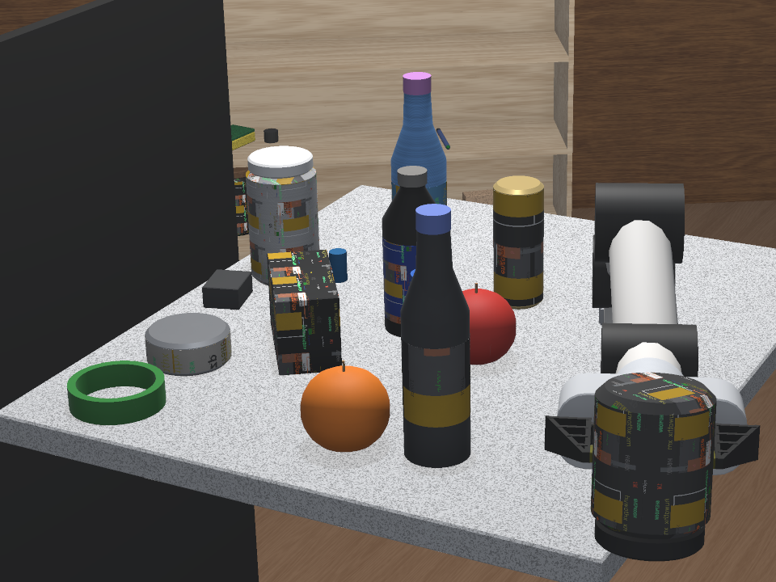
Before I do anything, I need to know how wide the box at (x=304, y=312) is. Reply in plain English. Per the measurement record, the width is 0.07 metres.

From what you told me, 0.07 metres.

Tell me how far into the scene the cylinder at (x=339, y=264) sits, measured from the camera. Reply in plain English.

It's 2.03 metres away.

